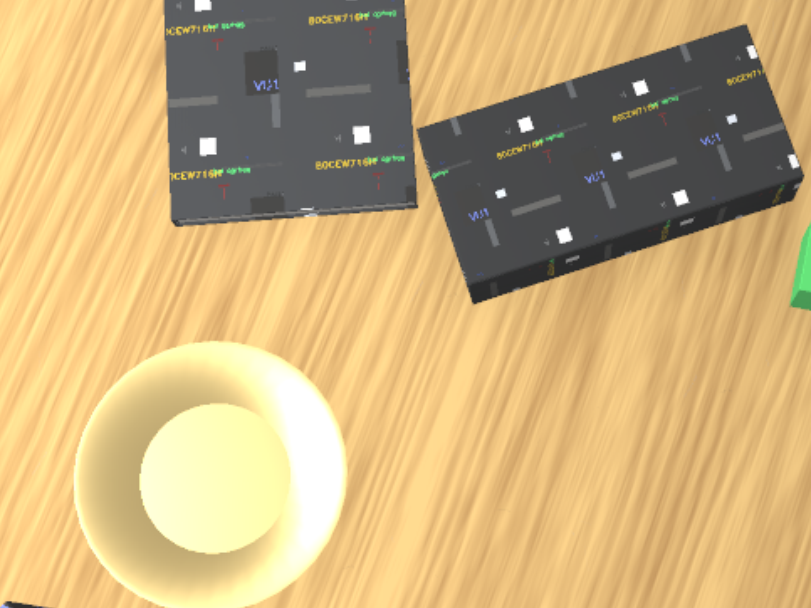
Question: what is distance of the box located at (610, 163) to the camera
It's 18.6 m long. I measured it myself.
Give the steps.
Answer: 18.6 m can't be right, so I'll go by the picture.
Physical size ≈ 18.6 cm
Edge pixels: (443, 217), (778, 108)
Size in the image = √((778 - 443)² + (217 - 108)²) = 352 px
Focal length ≈ 1530 px
Depth = focal length · physical size / size in the image = 1530 · 18.6 / 352 = 80.8 cm
